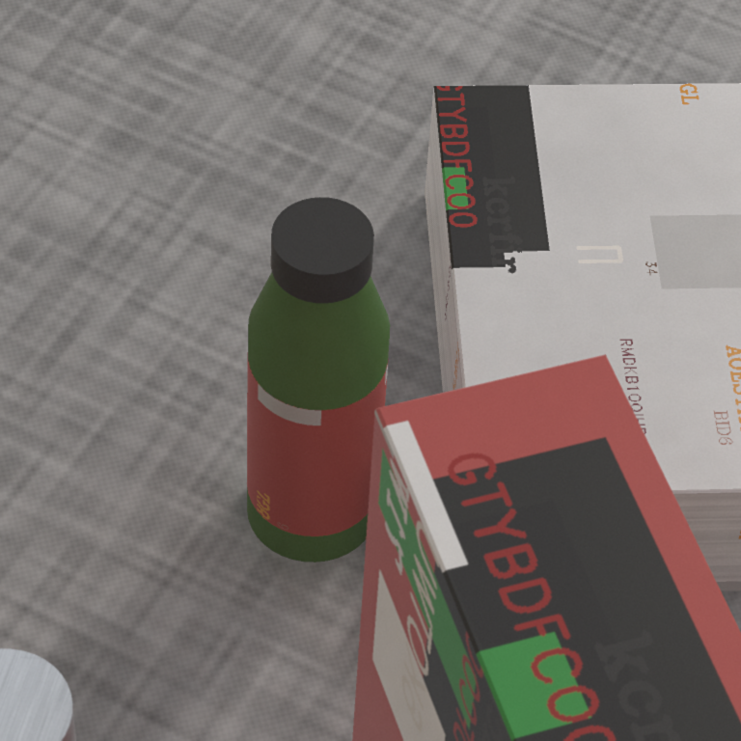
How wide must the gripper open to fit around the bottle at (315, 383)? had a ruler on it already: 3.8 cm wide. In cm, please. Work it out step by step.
Physical size ≈ 3.8 cm (as stated)
No estimate is needed, so the answer is 3.8 cm.
